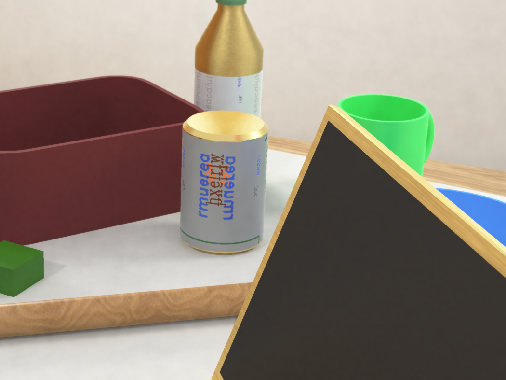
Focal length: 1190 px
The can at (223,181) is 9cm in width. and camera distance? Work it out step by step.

Real span = 9.0 cm, as given
Edges: (181, 180), (265, 184)
Apparent span = sqrt((265 - 181)**2 + (184 - 180)**2) = 84 px
Distance = focal length * real span / apparent span = 1190 * 9.0 / 84 = 127.5 cm
